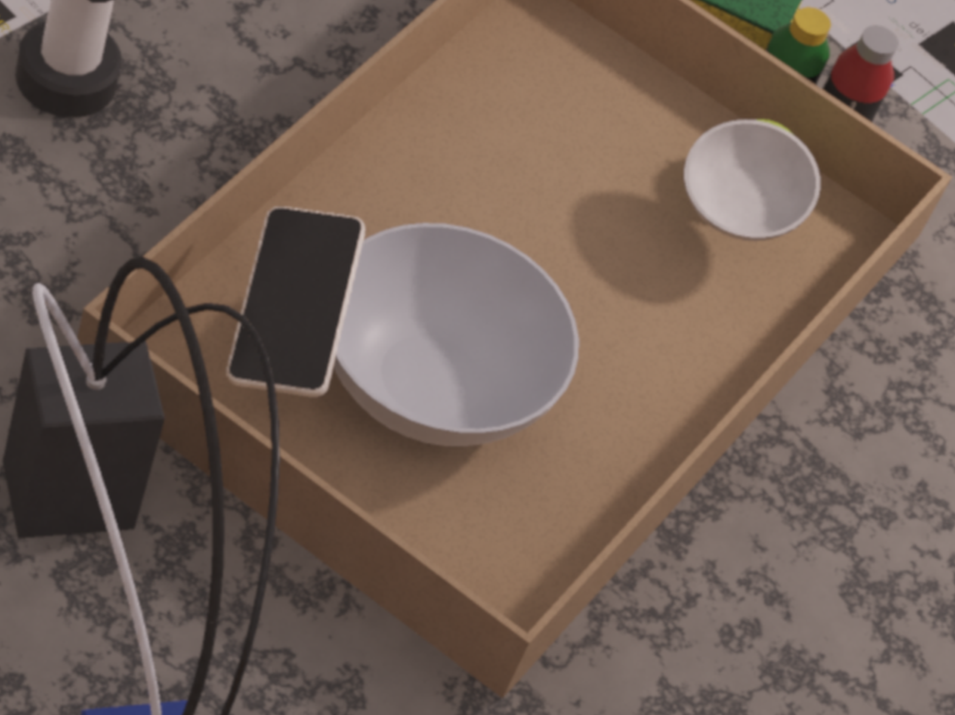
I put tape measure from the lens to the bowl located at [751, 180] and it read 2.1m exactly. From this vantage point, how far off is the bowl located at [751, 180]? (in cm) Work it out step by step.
Distance = 210.0 cm (given)
No estimate is needed, so the answer is 210.0 cm.
